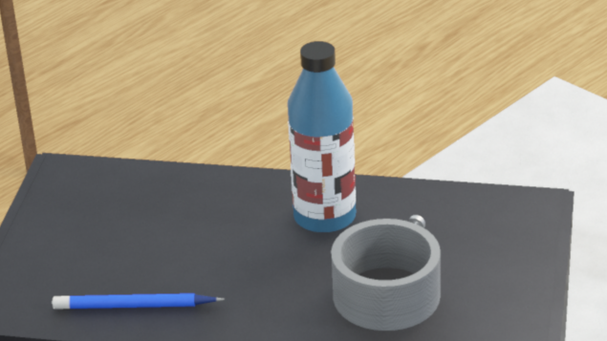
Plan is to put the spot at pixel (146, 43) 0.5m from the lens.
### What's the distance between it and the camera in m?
4.02m

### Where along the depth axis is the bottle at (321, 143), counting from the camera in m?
1.54m

